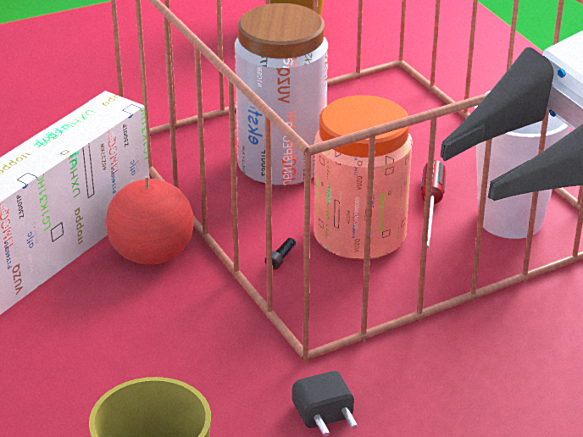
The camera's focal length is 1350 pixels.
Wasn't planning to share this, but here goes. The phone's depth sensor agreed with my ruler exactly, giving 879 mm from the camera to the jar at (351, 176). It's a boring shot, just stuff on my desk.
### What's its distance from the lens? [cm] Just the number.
87.9

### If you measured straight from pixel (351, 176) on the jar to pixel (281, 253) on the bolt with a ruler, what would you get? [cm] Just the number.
7.9

